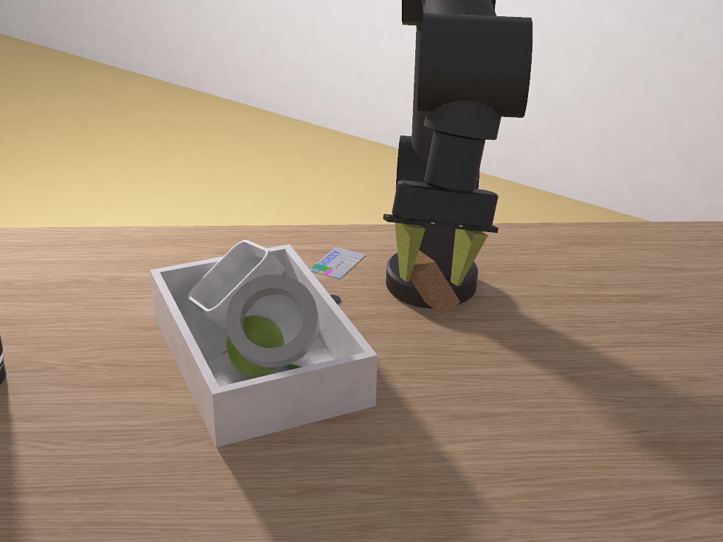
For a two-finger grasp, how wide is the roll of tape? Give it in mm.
110 millimetres

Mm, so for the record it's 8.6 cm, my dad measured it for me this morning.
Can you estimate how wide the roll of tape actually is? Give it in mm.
86 millimetres

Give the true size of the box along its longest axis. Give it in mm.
52 millimetres

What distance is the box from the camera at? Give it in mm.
808 millimetres

